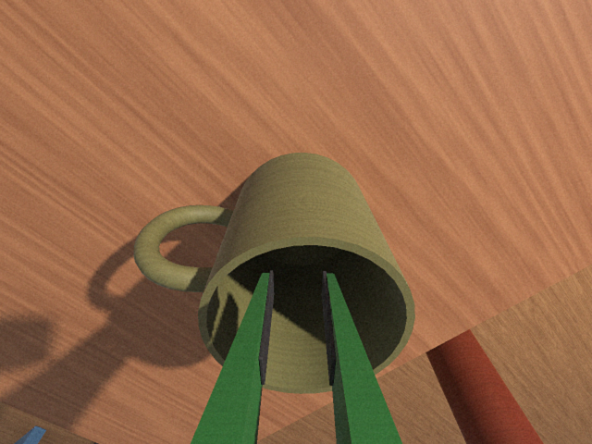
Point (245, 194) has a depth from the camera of 6 inches.
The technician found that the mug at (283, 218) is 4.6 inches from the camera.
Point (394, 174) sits 7.8 inches from the camera.
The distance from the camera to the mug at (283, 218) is 4.6 inches.
